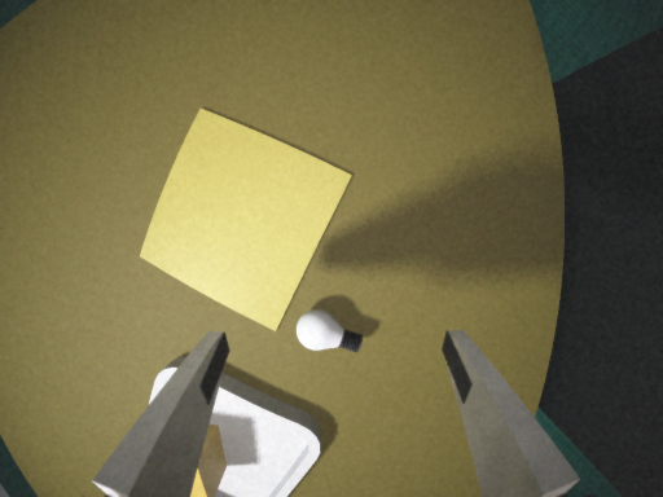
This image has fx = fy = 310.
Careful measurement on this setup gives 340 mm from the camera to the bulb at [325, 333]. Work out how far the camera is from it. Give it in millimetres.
340
